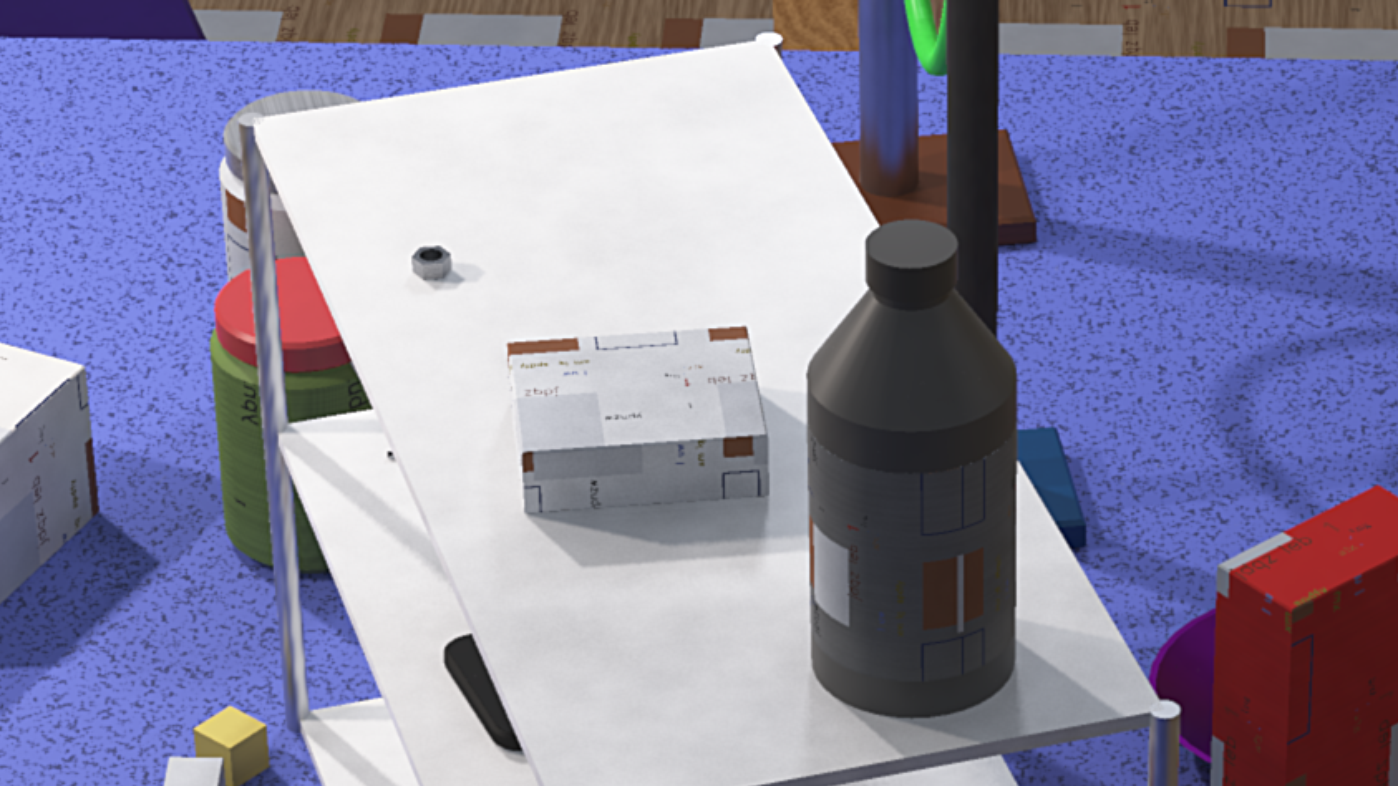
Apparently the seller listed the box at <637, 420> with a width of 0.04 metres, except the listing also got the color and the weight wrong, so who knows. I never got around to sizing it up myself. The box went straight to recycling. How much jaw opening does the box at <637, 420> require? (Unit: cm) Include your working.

Depth: about 212.0 cm
Opposite edges: (515, 428), (761, 410)
Span in the image = sqrt((761 - 515)^2 + (428 - 410)^2) = 247 px
Focal length: about 6060 px
Actual span = depth * span in the image / focal length = 212.0 * 247 / 6060 = 8.6 cm
